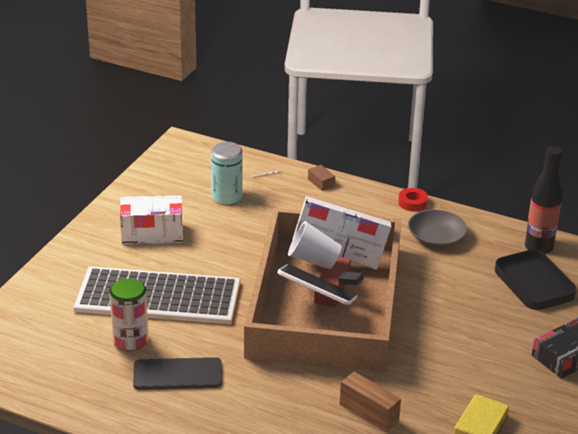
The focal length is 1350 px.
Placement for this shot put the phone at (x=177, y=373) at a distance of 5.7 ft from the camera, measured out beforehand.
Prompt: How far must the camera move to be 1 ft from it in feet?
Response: 4.7

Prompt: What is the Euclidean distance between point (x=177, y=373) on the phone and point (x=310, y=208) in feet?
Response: 1

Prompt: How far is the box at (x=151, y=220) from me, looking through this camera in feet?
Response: 6.4

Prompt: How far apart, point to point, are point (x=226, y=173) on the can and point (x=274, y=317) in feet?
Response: 0.9

